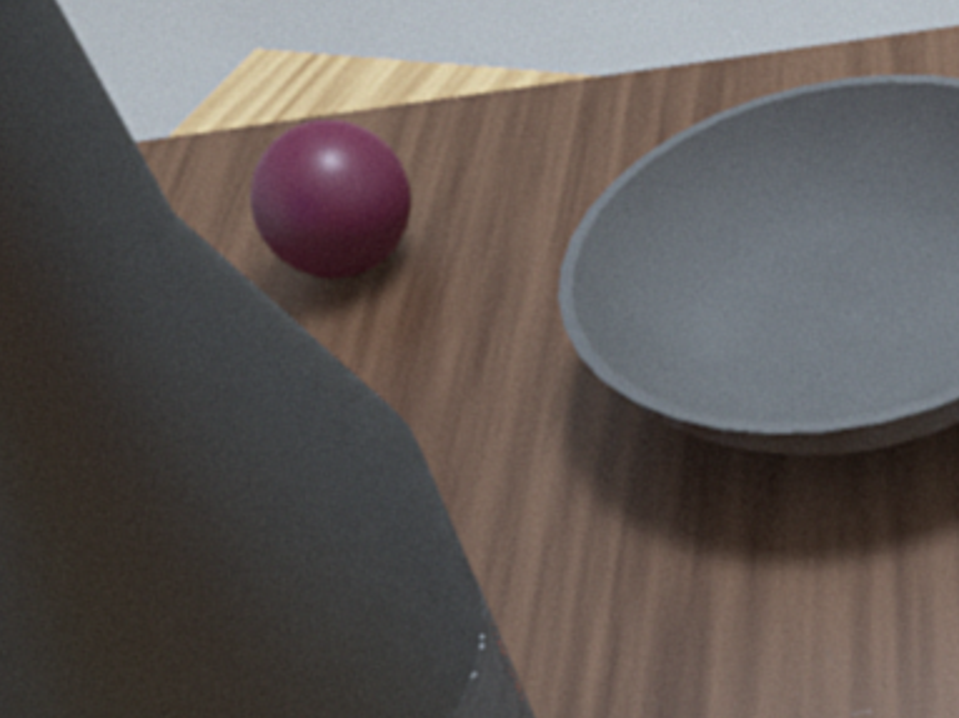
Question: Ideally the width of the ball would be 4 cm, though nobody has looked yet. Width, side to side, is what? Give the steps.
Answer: Depth ≈ 48.8 cm
Opposite edges: (251, 200), (409, 200)
Size in pixels = 409 − 251 = 158 px
Focal length ≈ 1980 px
True size = depth × size in pixels ÷ focal length = 48.8 × 158 ÷ 1980 = 3.9 cm
